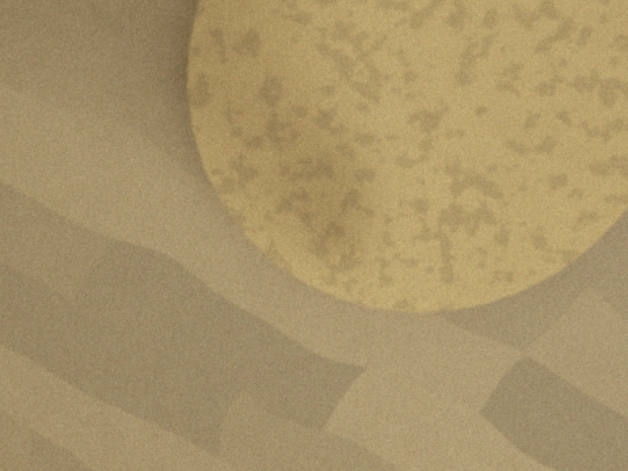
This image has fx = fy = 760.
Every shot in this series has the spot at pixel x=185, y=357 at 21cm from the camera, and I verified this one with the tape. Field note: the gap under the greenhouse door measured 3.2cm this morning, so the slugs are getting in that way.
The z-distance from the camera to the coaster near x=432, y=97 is 18cm.
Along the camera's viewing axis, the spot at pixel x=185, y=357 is 21cm out.
